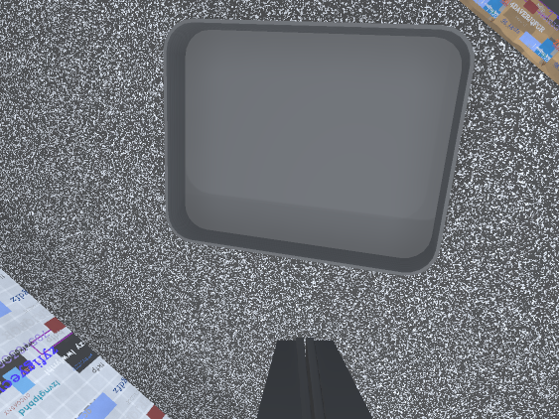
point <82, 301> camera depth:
0.511m.
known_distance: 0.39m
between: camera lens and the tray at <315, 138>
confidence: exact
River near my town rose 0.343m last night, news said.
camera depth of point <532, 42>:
1.096m.
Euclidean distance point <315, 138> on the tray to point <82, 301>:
0.358m.
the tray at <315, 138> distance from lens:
0.39m.
